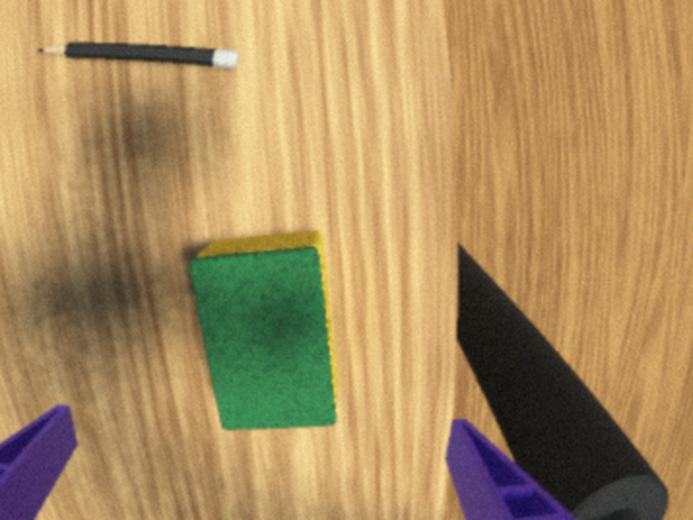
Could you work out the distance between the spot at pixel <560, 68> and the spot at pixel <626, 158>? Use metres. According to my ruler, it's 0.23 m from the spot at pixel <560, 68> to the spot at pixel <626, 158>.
0.23 m.
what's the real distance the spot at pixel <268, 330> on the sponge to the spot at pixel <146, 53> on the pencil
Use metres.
Approx. 0.143 m.
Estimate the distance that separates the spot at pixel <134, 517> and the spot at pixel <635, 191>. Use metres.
Approx. 1.044 m.
